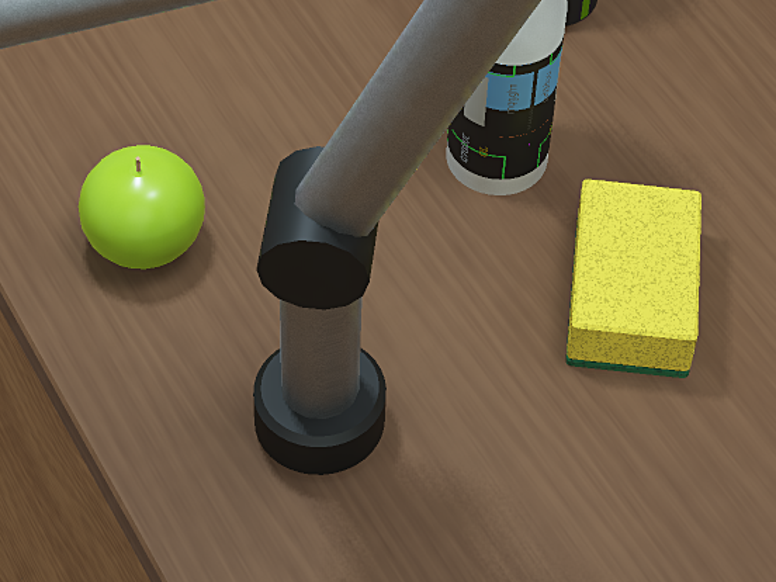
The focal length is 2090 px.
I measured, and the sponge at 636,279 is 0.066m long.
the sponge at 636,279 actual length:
0.066m
